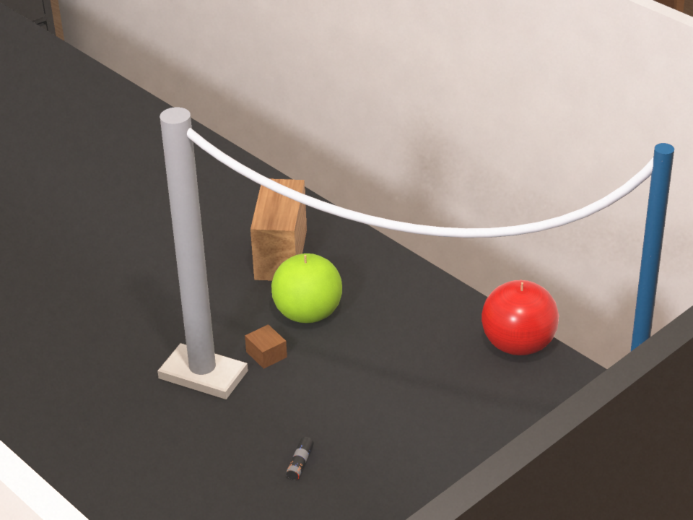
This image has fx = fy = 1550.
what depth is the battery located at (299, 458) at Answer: around 158 cm
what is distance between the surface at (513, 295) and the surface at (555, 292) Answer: around 61 cm
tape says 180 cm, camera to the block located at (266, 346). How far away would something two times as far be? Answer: 360 cm
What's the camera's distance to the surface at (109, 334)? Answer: around 186 cm
